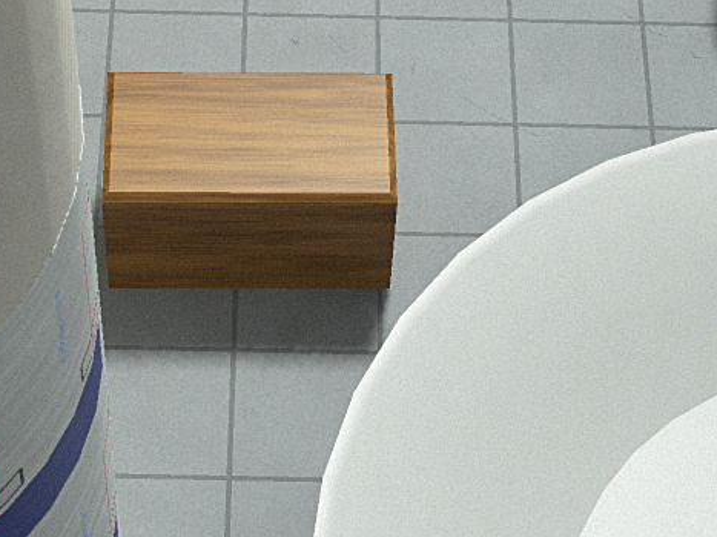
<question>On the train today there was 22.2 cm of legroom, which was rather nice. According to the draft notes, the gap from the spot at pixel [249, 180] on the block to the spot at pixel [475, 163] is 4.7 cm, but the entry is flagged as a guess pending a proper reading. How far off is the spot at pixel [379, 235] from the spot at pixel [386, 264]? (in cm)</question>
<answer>About 0.9 cm, straight-line.</answer>
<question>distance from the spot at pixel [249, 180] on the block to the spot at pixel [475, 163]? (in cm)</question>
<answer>Close to 6 cm.</answer>
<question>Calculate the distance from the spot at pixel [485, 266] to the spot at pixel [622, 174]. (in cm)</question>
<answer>The distance is about 3.3 cm.</answer>
